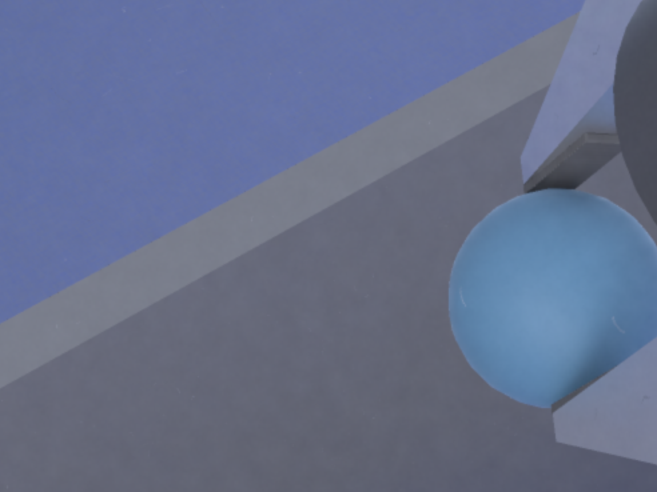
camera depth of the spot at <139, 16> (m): 1.8
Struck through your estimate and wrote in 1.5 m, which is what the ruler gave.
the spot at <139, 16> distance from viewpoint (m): 1.5
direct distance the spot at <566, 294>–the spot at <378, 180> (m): 0.2
